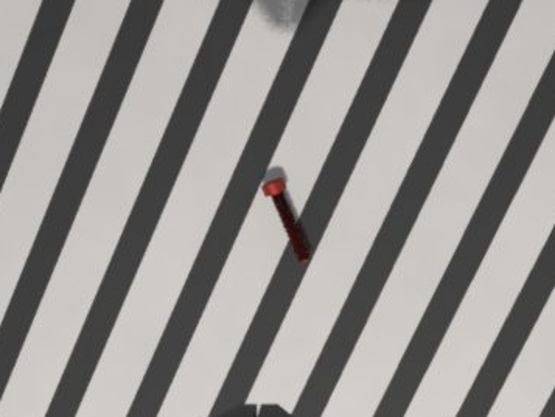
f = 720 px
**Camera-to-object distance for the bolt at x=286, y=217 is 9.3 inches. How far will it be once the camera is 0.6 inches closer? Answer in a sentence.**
That comes to 8.7 inches.

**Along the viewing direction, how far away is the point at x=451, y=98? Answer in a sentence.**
The camera is 9.2 inches from the point at x=451, y=98.

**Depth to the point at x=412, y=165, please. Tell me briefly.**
9.3 inches.

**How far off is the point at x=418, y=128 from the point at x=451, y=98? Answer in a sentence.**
It comes to 0.6 inches.

